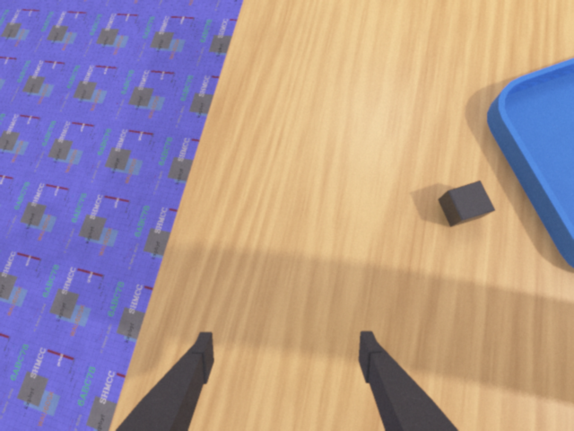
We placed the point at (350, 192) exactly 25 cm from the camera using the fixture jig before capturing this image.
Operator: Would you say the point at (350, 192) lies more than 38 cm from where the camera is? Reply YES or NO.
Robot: NO
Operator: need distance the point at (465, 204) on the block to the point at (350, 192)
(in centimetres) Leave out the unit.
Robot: 8
